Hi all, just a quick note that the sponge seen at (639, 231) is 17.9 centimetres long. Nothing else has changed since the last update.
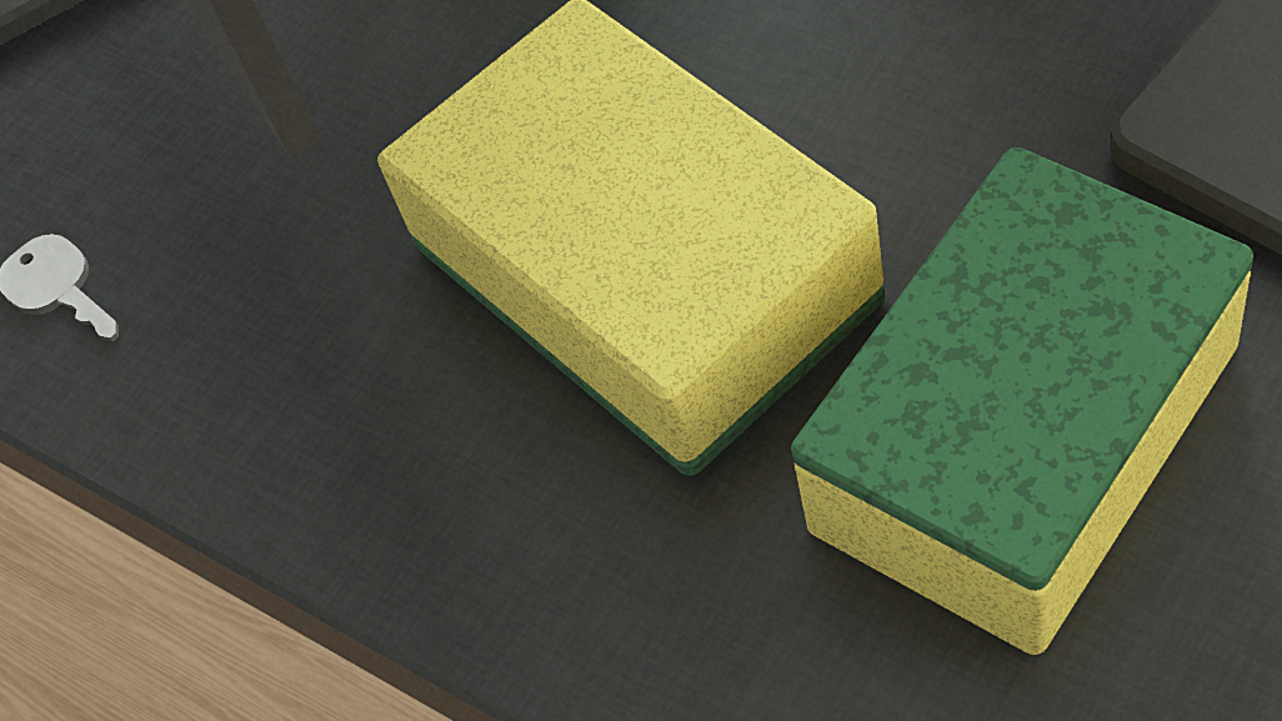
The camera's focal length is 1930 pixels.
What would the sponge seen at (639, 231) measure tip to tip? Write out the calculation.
Actual size ~ 17.9 cm (as stated)
No estimate is needed, so the answer is 17.9 cm.
